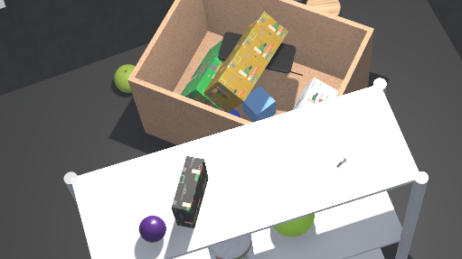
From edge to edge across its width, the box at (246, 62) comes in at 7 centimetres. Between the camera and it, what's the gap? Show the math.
Real size = 7.0 cm (from the question)
Endpoints: (231, 52), (261, 72)
Apparent size = sqrt((261 - 231)^2 + (72 - 52)^2) = 36 px
Focal length ≈ 940 px
Depth = focal length * real size / apparent size = 940 * 7.0 / 36 = 182.8 cm
